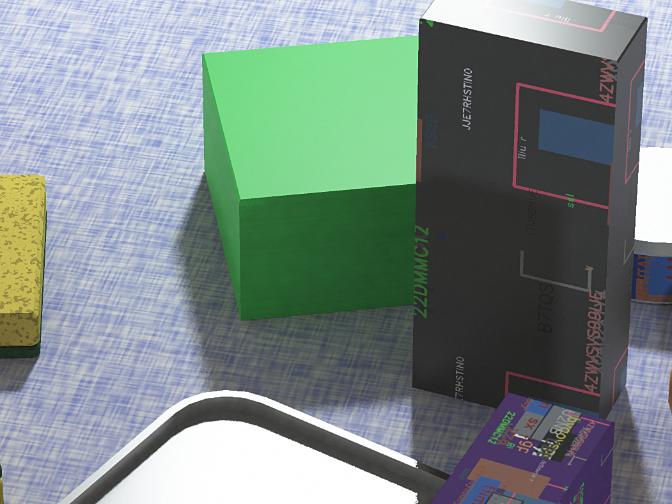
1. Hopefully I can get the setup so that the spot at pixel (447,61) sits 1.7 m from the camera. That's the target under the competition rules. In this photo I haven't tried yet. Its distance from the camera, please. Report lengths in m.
about 1.57 m
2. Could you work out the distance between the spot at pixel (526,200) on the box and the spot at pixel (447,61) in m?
about 0.07 m
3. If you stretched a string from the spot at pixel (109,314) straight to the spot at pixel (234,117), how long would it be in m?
about 0.11 m
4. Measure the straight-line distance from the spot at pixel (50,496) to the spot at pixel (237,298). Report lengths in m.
about 0.15 m
